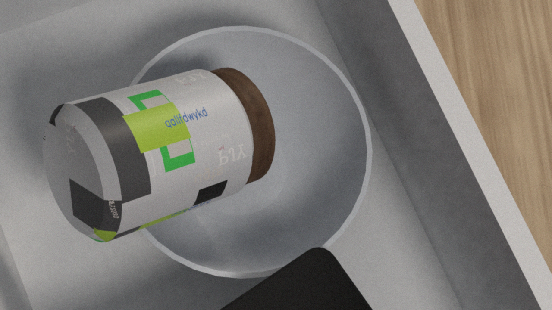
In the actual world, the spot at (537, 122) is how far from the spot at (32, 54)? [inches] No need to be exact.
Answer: 13 in
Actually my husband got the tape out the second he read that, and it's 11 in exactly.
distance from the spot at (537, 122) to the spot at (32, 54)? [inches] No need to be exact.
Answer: 11 in
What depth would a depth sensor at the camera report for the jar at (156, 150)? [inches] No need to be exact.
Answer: 14 in
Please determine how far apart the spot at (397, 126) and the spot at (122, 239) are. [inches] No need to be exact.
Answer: 6 in
